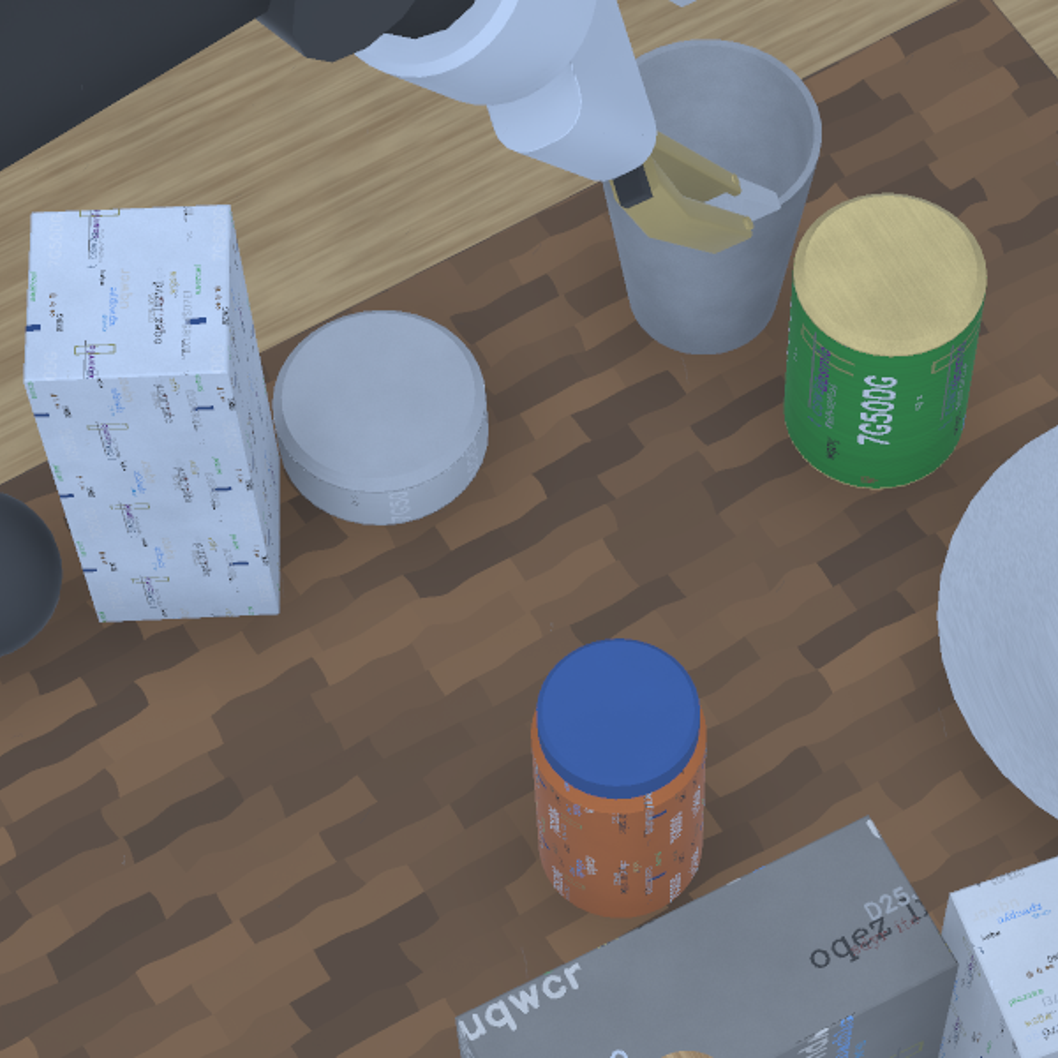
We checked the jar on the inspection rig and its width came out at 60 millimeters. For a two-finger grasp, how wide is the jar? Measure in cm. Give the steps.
Physical span = 6.0 cm (as stated)
There's nothing to calculate: the width is 6.0 cm.
